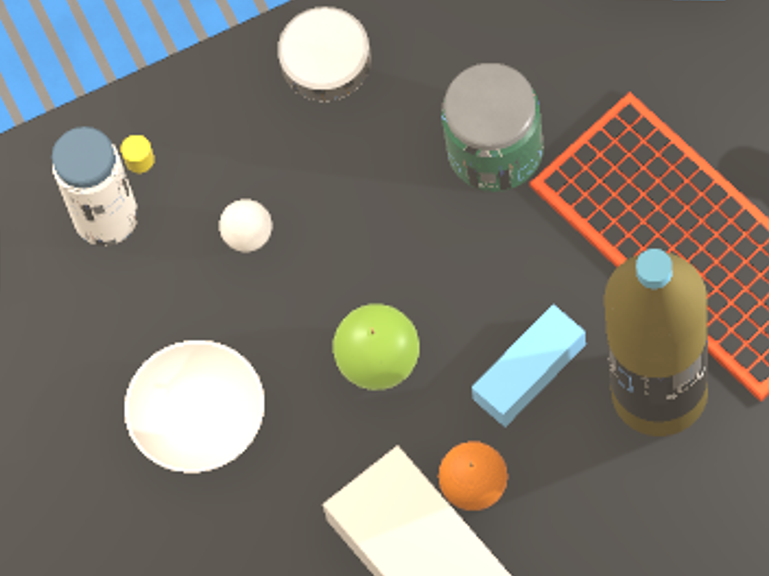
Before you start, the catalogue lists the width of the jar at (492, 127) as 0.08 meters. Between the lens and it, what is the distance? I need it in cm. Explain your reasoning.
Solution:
Physical size = 8.0 cm, as given
Endpoints: (444, 134), (541, 120)
Apparent size = √((541 − 444)² + (134 − 120)²) = 98 px
Focal length ≈ 4000 px
Depth = focal length × physical size ÷ apparent size = 4000 × 8.0 ÷ 98 = 326.5 cm
